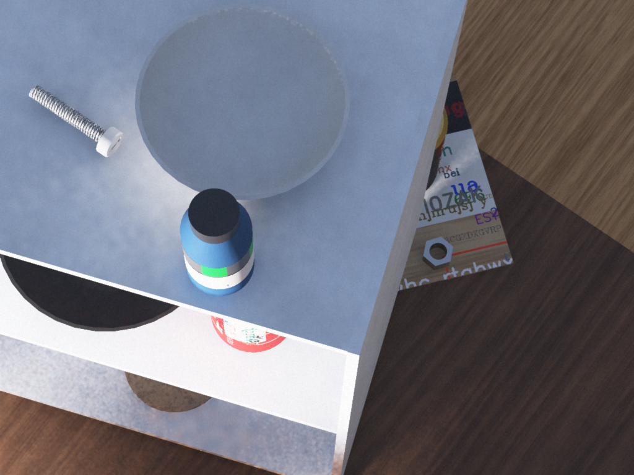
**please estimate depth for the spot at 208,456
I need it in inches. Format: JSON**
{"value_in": 57.6}

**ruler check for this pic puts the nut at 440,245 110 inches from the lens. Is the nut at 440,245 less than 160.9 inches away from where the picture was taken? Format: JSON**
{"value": true}

